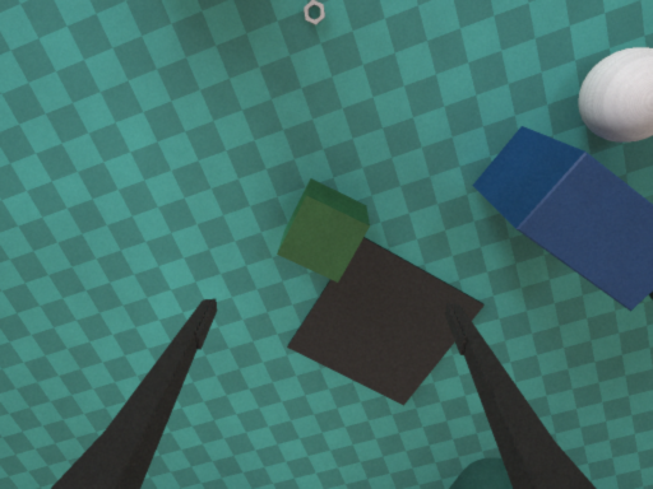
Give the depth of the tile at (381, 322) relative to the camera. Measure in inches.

roughly 12 inches

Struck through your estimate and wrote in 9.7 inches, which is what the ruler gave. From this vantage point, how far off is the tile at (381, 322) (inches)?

9.7 inches

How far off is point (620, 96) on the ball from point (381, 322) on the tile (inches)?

roughly 5.6 inches

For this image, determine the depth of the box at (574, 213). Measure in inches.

roughly 6.4 inches

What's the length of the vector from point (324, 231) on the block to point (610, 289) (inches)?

roughly 4.3 inches

